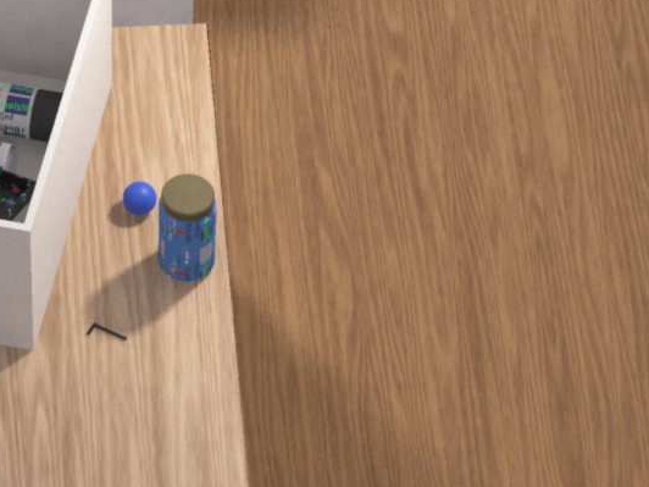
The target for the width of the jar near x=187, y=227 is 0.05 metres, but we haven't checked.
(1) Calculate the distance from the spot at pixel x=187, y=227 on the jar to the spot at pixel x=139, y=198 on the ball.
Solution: 0.13 metres
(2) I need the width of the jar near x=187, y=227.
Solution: 0.06 metres
